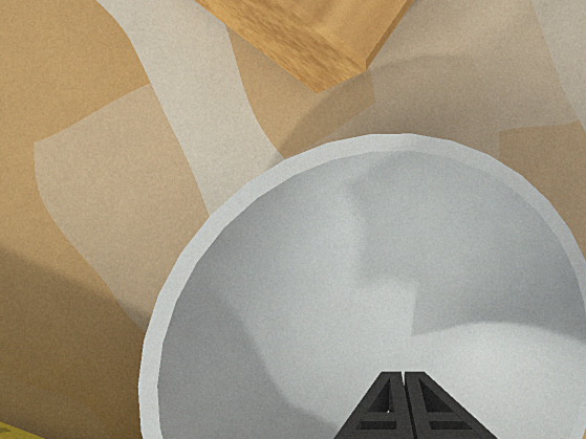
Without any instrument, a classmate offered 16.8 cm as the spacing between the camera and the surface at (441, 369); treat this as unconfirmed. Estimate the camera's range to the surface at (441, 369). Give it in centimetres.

13.4 cm

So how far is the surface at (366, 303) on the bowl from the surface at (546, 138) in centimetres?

5.8 cm

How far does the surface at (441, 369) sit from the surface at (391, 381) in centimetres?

2.8 cm

